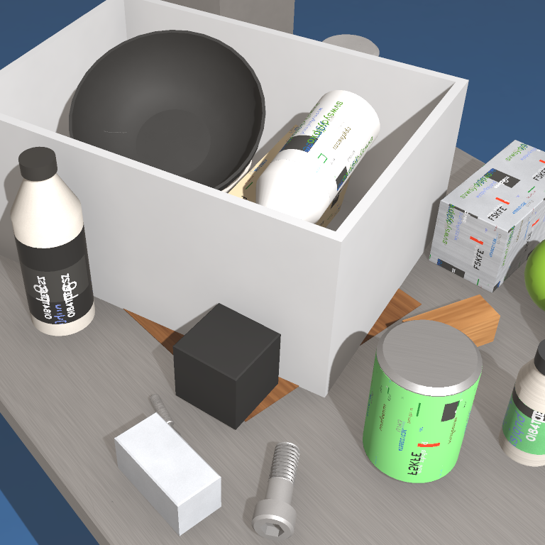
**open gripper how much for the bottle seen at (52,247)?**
58mm

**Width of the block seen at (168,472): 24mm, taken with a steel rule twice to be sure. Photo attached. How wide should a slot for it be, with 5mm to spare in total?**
29mm

